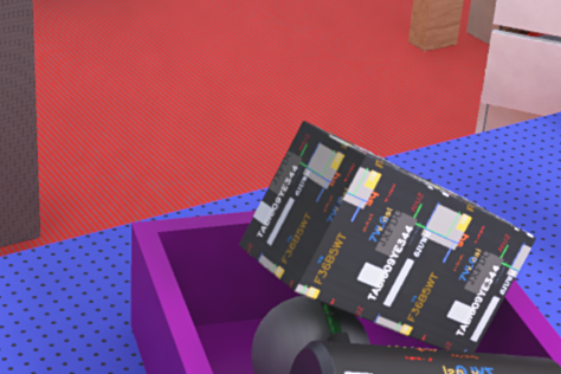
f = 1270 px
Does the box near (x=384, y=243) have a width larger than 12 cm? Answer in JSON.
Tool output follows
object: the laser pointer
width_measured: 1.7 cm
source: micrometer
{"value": false}

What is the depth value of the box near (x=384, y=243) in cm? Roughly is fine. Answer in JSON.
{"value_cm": 64}

